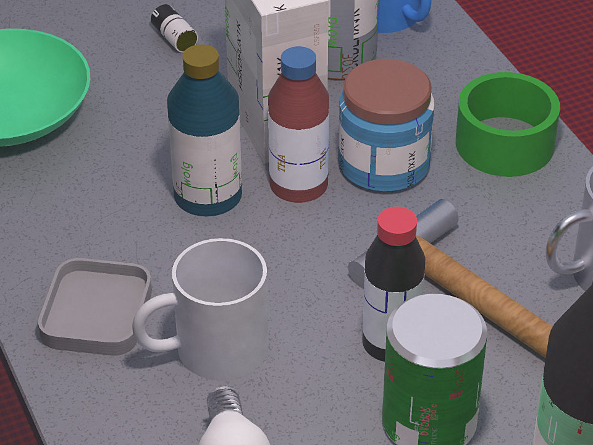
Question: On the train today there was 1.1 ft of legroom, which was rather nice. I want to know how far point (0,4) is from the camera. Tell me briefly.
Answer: Depth: 5.6 ft.

